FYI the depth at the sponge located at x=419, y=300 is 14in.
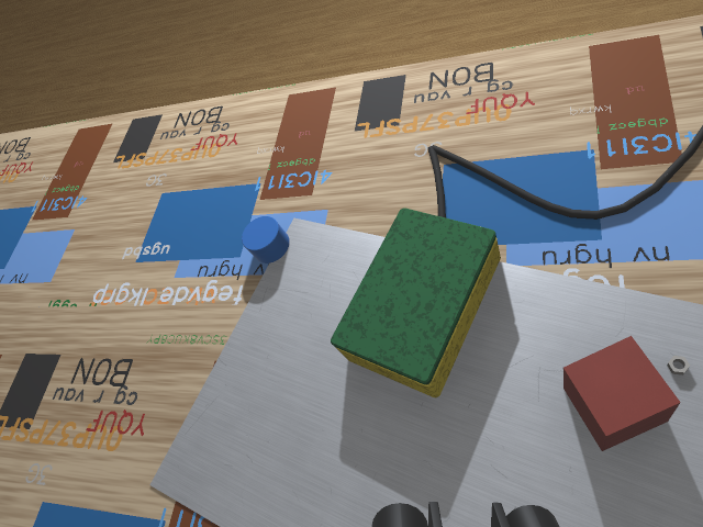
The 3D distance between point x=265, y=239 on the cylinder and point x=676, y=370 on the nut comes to 12.3in.
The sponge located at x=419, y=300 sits 14in from the camera.
